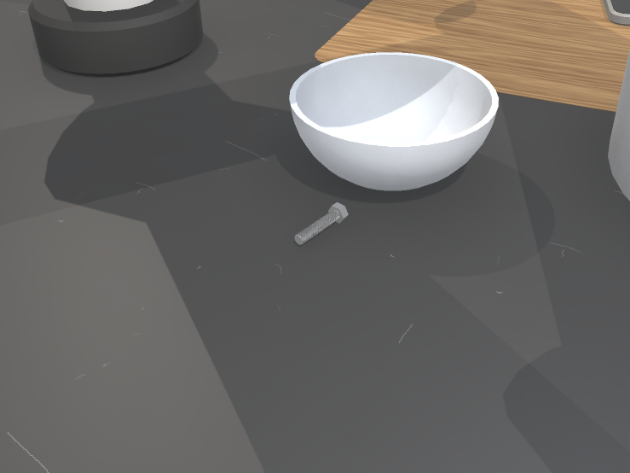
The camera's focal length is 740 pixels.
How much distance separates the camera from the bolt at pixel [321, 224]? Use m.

about 0.322m

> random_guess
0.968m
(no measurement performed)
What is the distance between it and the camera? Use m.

about 0.322m

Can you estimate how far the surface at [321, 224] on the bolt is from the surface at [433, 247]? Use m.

about 0.049m

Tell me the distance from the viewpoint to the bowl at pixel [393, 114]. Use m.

about 0.389m

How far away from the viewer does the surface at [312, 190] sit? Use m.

about 0.353m

